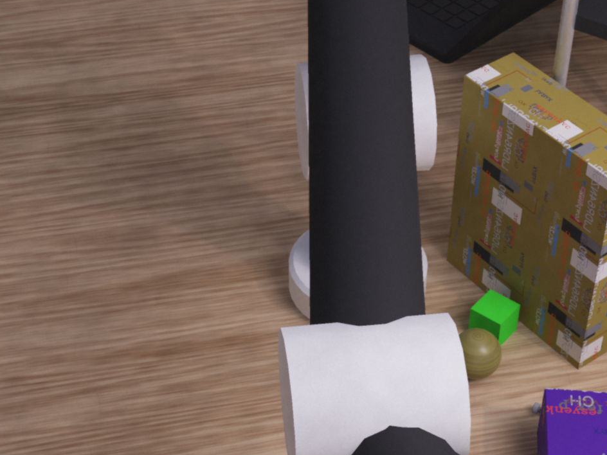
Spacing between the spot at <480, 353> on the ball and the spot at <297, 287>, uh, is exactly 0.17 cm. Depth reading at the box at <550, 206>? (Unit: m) around 1.15 m
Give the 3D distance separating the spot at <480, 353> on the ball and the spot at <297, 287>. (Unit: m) 0.17 cm can't be right. It looks like about 0.174 m.
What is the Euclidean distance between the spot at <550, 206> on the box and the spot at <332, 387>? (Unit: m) around 0.399 m
